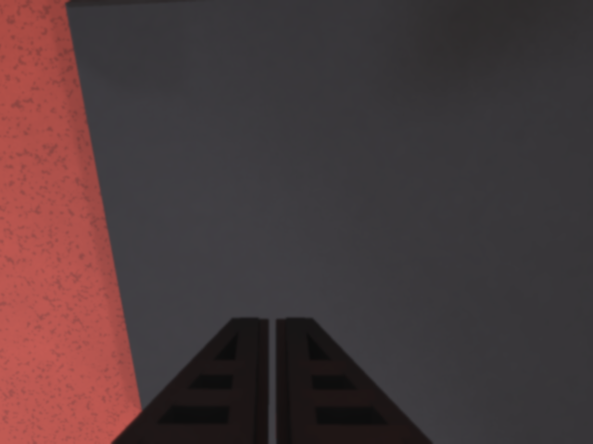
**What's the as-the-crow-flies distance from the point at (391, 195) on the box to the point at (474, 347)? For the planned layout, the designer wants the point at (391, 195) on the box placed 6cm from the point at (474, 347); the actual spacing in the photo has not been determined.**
4.9cm.

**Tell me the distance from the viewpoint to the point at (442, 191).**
14cm.

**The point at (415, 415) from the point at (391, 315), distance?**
3.4cm.

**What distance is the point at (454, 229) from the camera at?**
14.4cm.

